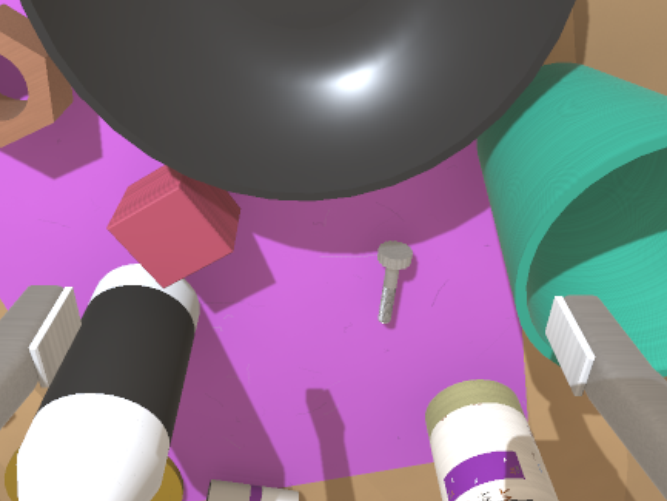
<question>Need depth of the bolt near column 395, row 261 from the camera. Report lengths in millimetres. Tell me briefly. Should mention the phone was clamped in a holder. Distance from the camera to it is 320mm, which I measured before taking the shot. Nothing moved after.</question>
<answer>Based on your figure, 320mm.</answer>
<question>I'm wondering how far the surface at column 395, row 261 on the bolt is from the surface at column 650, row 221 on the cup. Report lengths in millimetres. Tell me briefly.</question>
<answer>I get 122mm.</answer>
